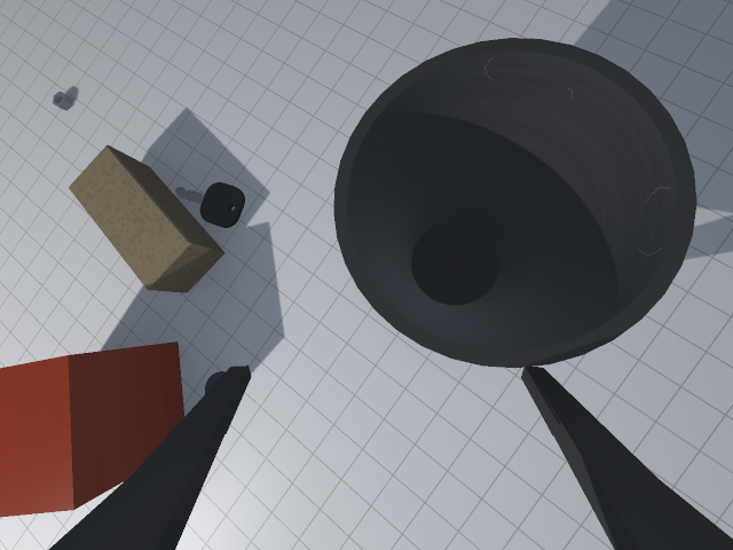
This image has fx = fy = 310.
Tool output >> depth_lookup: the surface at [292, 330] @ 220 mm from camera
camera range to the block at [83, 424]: 163 mm
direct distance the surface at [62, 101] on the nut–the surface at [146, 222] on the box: 181 mm
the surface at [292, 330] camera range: 220 mm
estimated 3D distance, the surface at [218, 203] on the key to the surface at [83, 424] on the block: 156 mm
